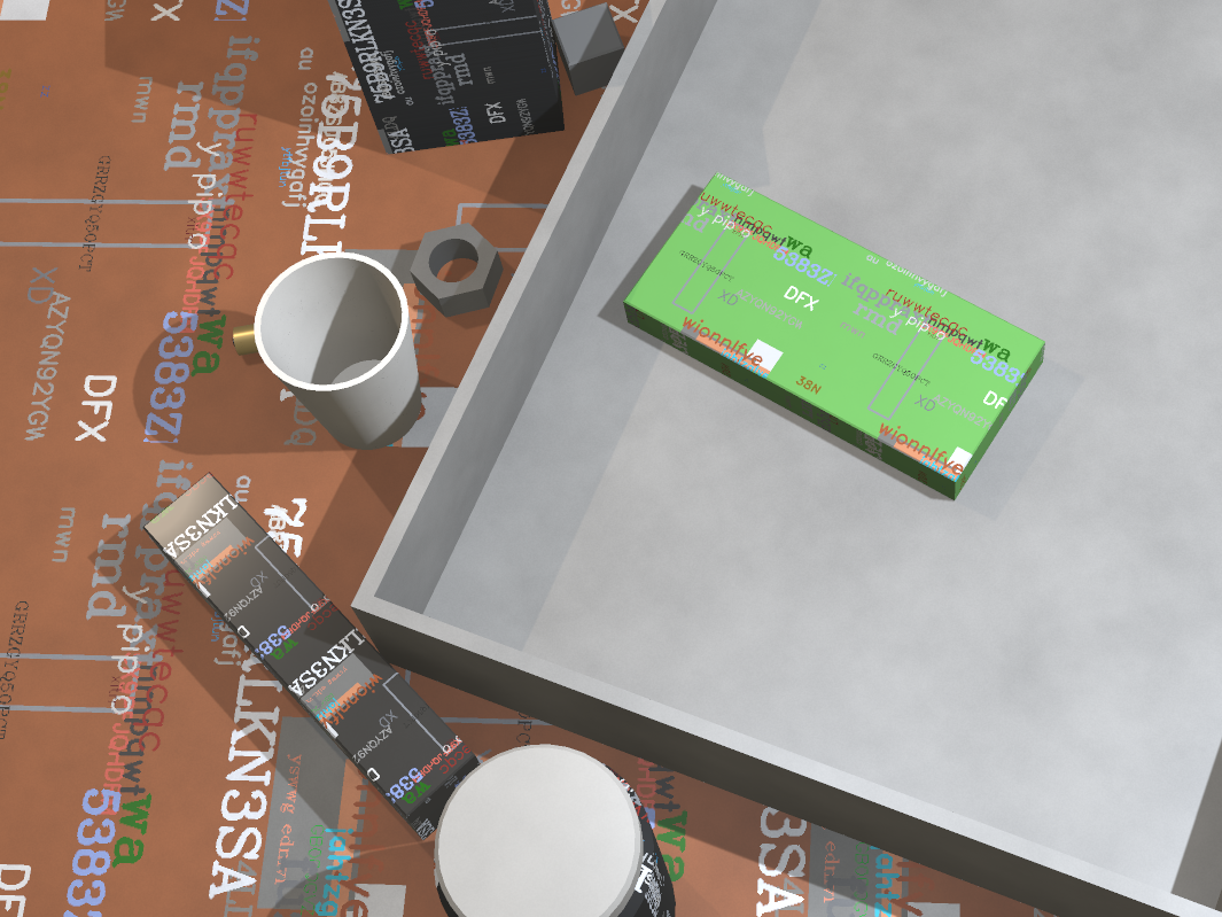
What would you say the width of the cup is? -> Around 3.8 inches across.
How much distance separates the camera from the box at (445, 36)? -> Maybe 44 inches.
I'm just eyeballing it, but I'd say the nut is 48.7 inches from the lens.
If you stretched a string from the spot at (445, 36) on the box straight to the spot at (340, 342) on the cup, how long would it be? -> 6.2 inches
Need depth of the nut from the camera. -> Estimated at 46 inches.
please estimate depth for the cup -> I'd say 44.7 inches.
